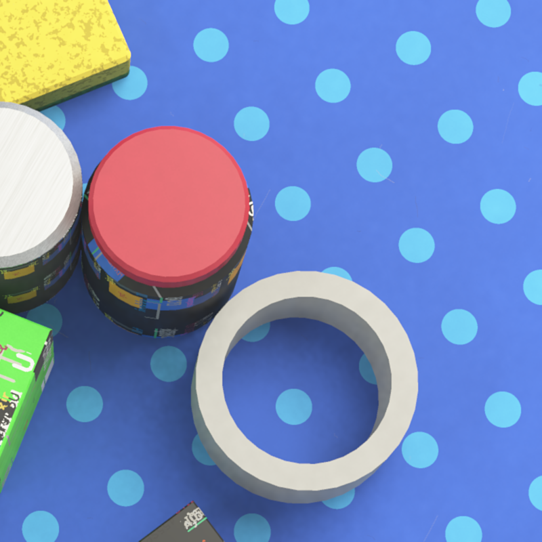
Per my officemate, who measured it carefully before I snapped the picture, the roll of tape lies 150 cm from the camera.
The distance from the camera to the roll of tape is 150 cm.
